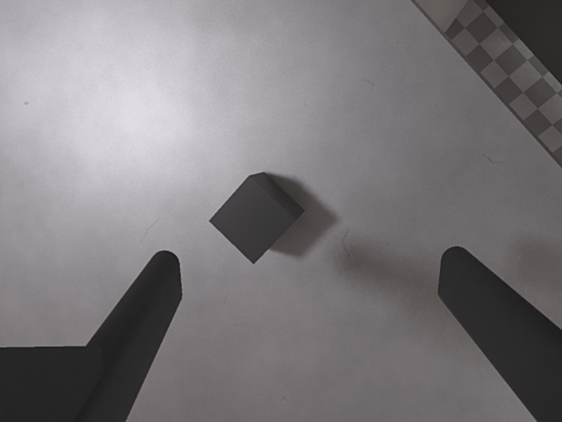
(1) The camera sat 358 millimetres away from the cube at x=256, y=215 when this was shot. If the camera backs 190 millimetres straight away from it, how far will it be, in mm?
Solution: 548 millimetres.
